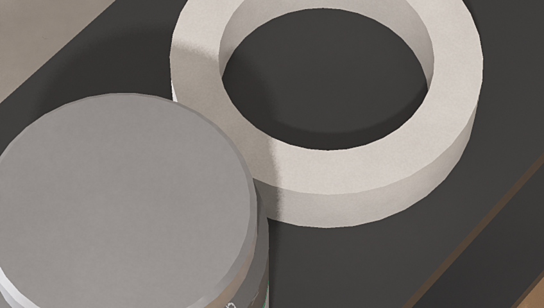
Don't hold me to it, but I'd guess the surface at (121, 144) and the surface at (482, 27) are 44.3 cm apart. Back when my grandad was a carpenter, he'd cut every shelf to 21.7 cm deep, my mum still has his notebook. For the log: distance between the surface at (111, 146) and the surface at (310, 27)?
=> About 15.7 cm, straight-line.
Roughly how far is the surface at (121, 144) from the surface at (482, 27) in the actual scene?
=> They're about 18.9 cm apart.
